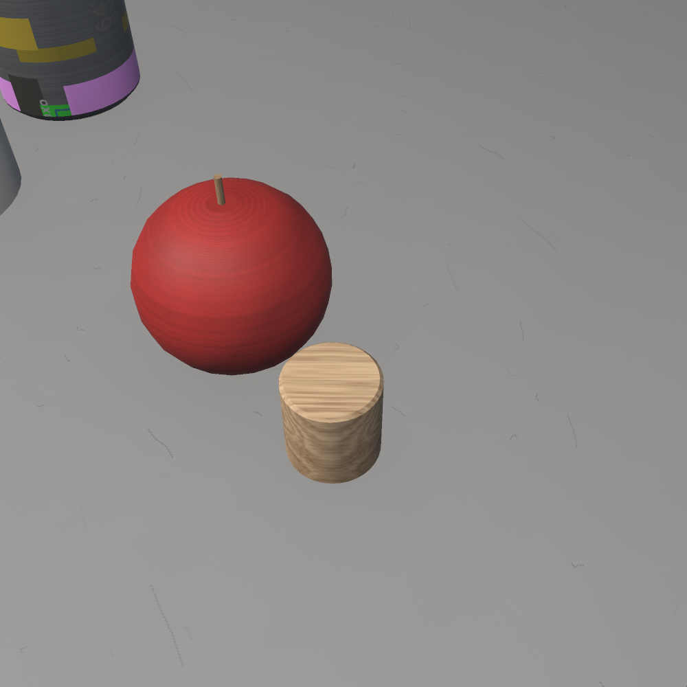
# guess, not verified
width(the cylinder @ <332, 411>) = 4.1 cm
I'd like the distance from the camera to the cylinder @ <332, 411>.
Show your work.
Real size ≈ 3.1 cm
Edges: (282, 412), (382, 412)
Size in the image = 382 - 282 = 100 px
Focal length ≈ 770 px
Depth = focal length · real size / size in the image = 770 · 3.1 / 100 = 23.9 cm
